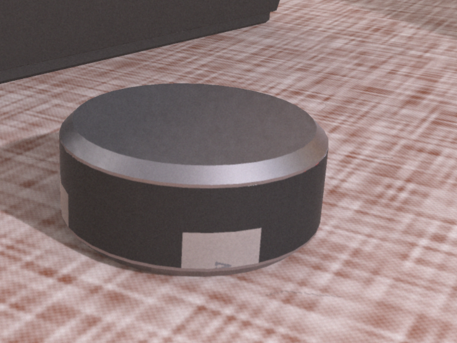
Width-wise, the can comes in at 8.1 cm.
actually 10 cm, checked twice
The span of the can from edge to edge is 10 cm.
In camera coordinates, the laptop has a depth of 50.1 cm.
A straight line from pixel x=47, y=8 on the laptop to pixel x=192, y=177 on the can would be 25.2 cm long.
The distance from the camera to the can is 28.2 cm.
